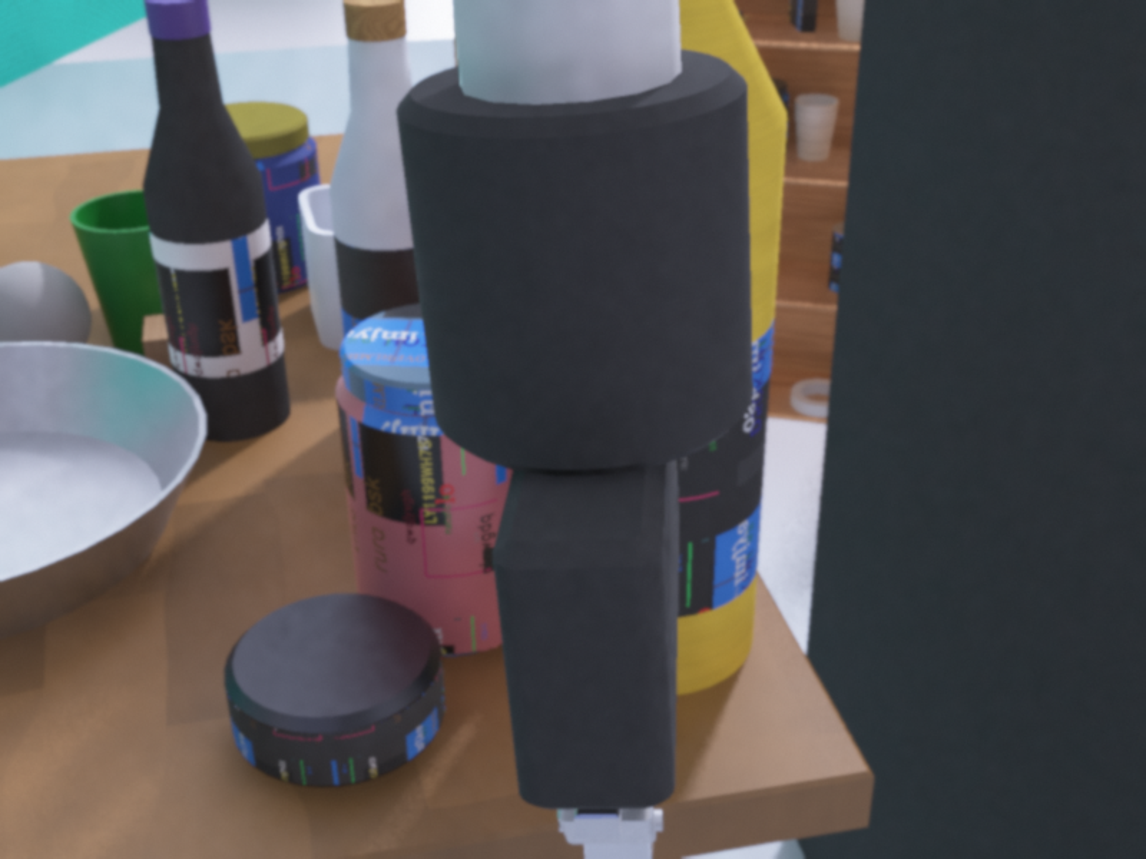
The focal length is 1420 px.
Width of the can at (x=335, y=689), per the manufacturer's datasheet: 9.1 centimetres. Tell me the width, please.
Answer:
9.1 centimetres
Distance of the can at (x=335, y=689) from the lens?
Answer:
60.3 centimetres
